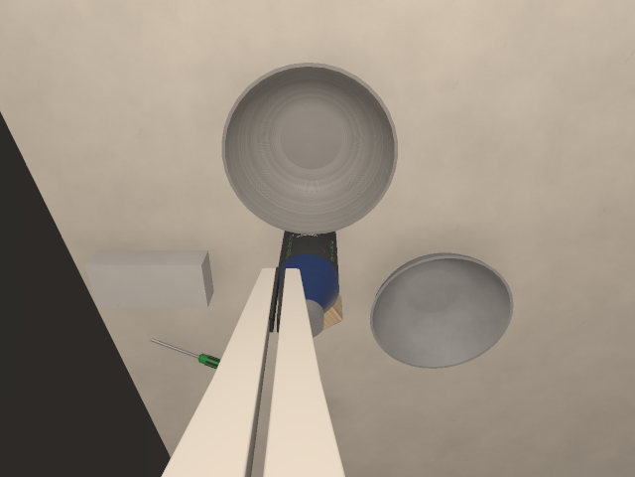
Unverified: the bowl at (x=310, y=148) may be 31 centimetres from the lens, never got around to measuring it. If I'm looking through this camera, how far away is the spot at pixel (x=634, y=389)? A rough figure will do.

The camera is 59 centimetres from the spot at pixel (x=634, y=389).

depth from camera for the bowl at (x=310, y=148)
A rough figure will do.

Approximately 43 centimetres.

